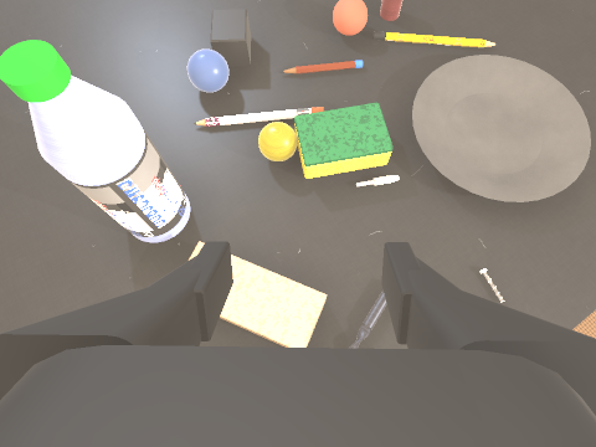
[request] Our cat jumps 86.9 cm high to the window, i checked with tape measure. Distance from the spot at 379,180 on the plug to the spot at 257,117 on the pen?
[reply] 14.2 cm.
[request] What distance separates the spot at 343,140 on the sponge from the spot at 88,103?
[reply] 21.7 cm.
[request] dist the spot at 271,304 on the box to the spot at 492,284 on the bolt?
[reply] 19.5 cm.
